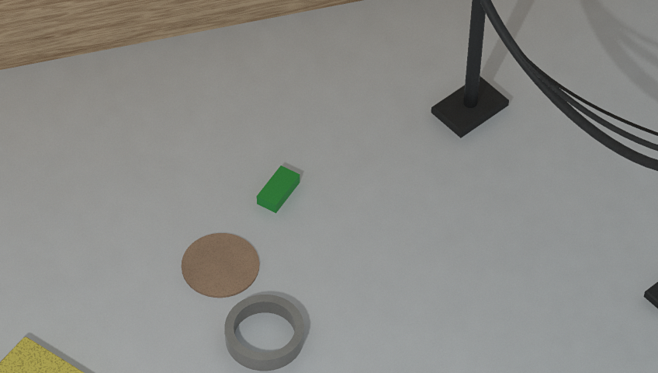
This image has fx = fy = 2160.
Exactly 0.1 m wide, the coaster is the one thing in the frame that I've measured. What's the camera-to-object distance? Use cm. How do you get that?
Actual size ~ 10.0 cm (as stated)
Opposite edges: (181, 265), (258, 265)
Apparent size = 258 - 181 = 77 px
Depth = focal length * actual size / apparent size = 2160 * 10.0 / 77 = 280.5 cm
